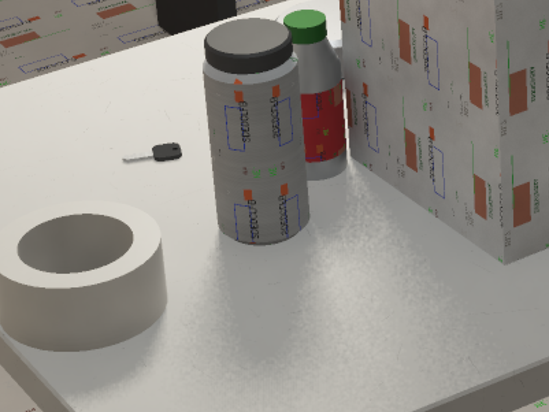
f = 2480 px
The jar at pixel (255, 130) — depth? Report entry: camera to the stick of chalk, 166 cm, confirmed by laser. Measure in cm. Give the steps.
Actual span ≈ 15.5 cm
Edge pixels: (246, 18), (264, 244)
Span in pixels = √((264 − 246)² + (244 − 18)²) = 227 px
Distance = focal length × actual span / span in pixels = 2480 × 15.5 / 227 = 169.3 cm
